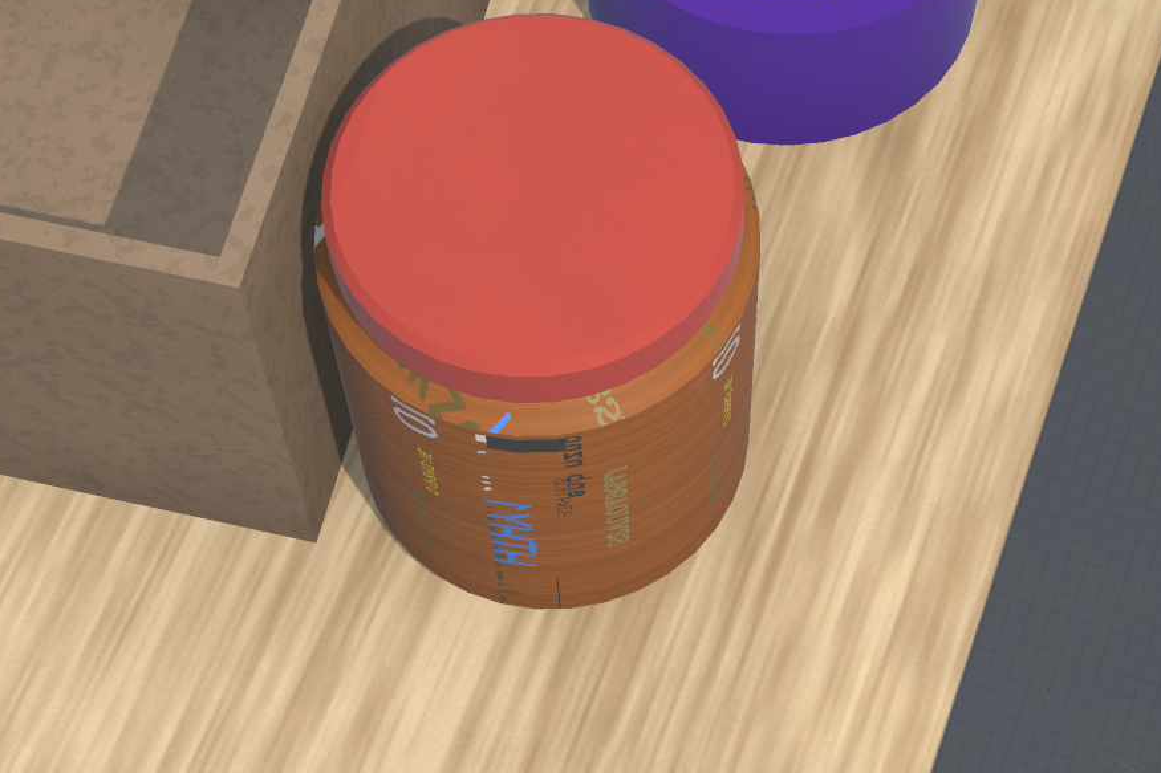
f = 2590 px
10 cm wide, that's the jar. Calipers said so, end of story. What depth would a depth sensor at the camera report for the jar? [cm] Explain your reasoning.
Actual size = 10.0 cm, as given
Opposite edges: (324, 310), (755, 310)
Apparent size = 755 - 324 = 431 px
Depth = focal length * actual size / apparent size = 2590 * 10.0 / 431 = 60.1 cm
